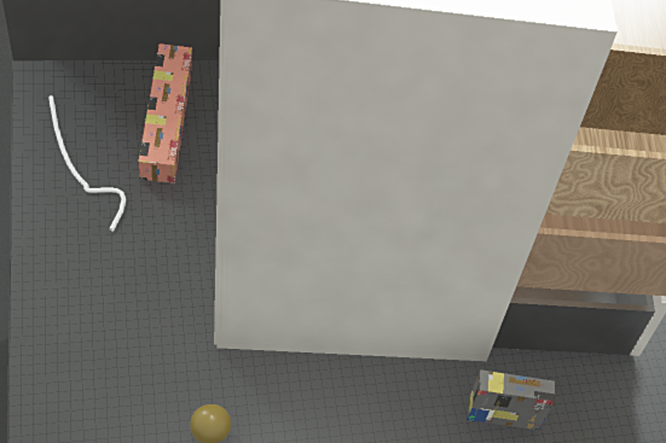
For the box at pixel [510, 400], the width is 0.09 m.
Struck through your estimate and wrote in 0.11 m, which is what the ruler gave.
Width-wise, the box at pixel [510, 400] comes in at 0.11 m.
